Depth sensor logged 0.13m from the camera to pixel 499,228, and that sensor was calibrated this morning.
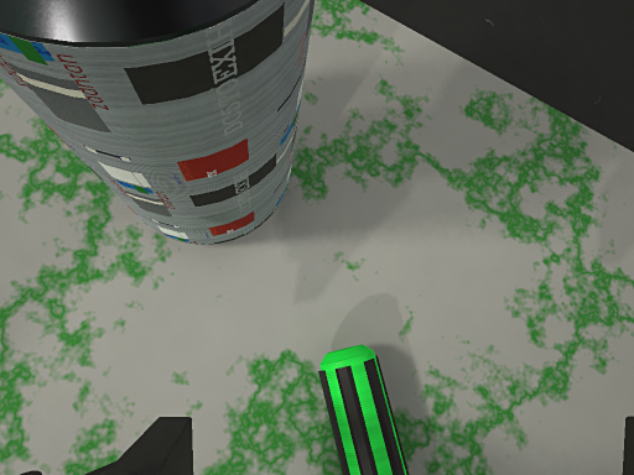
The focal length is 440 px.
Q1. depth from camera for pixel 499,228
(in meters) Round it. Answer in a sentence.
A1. Along the camera's viewing axis, pixel 499,228 is 0.13m out.

